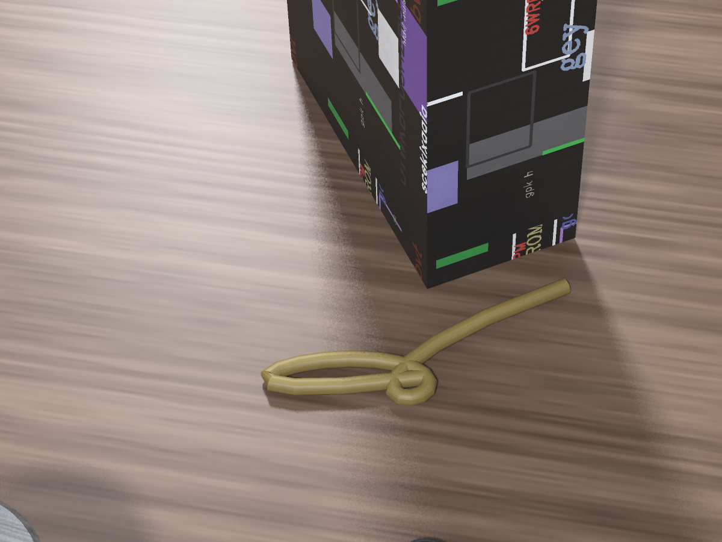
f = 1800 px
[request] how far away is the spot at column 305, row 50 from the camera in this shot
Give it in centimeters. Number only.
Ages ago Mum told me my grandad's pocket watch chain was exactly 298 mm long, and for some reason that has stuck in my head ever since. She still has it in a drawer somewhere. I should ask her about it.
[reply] 74.7
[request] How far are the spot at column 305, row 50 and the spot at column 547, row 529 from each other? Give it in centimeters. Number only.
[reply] 23.8
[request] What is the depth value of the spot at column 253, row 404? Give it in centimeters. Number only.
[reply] 65.7
